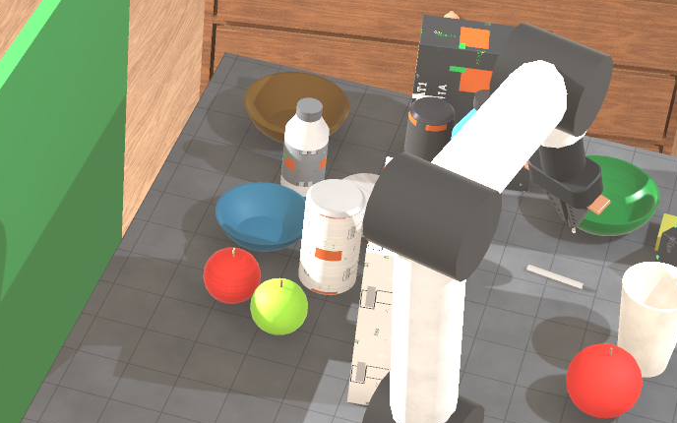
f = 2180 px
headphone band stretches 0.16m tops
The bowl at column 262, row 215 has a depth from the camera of 2.55m.
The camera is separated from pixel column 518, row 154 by 2m.
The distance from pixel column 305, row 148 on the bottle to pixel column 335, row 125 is 0.14m.
